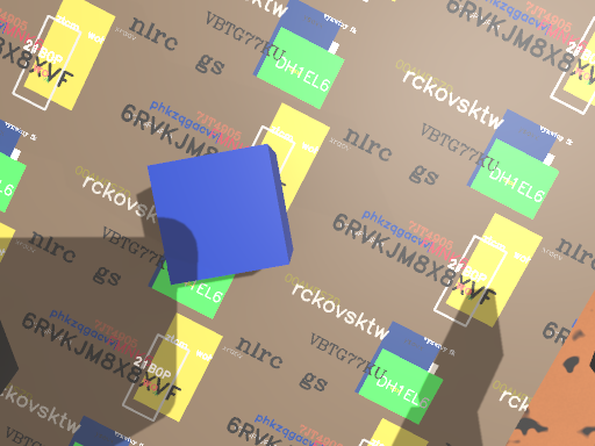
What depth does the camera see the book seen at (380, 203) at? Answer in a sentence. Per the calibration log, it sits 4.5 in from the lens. That's given as 4.5 in.
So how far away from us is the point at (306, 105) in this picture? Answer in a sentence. The depth is 4.5 in.
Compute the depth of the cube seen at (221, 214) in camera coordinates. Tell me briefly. 3.6 in from the camera.
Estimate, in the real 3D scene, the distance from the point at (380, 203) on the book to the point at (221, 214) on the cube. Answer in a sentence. I get 1.6 in.
